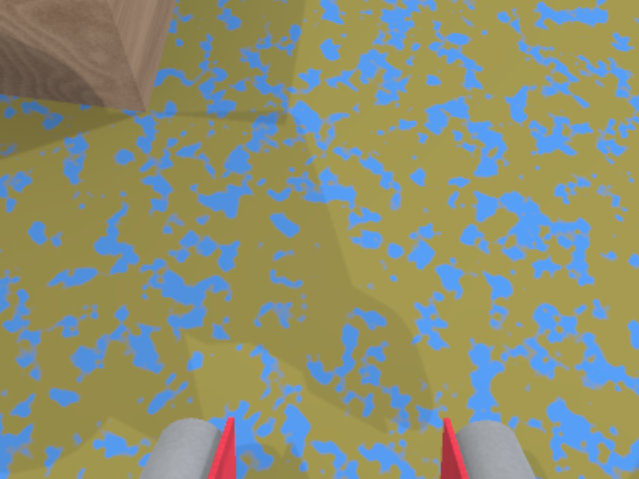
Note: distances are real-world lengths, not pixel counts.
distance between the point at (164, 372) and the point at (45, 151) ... 54 mm
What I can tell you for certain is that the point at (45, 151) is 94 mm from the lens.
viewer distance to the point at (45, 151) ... 94 mm
